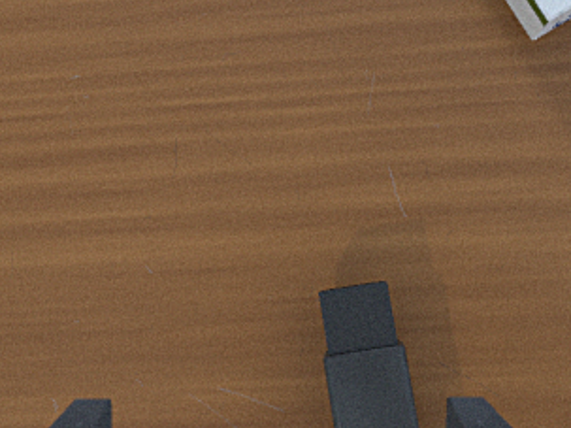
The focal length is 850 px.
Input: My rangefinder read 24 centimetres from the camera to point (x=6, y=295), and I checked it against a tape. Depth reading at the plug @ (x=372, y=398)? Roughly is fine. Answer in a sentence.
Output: The z-distance from the camera to the plug @ (x=372, y=398) is 21 centimetres.
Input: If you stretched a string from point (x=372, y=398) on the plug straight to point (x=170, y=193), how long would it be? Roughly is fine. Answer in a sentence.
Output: Between point (x=372, y=398) on the plug and point (x=170, y=193), the distance is 8 centimetres.
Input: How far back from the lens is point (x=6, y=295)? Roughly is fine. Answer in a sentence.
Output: Point (x=6, y=295) sits 24 centimetres from the camera.
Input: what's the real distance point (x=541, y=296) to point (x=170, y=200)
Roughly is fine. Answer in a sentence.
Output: As the crow flies, point (x=541, y=296) to point (x=170, y=200) is 10 centimetres.
